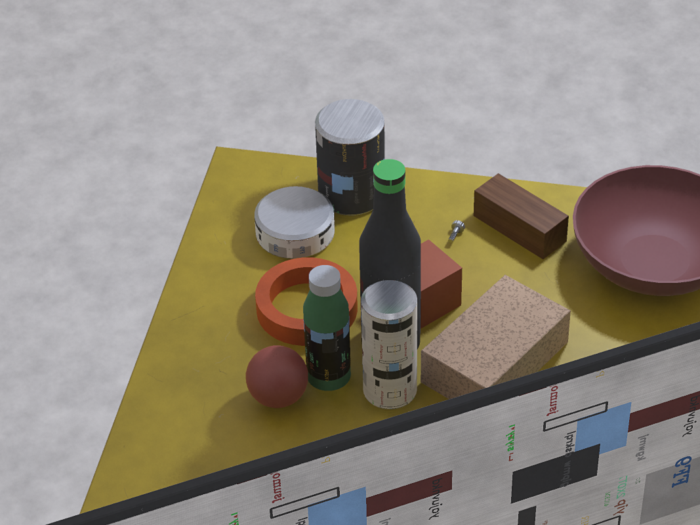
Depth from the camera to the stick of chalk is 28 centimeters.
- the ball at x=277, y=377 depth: 182 centimeters
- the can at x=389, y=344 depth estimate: 179 centimeters
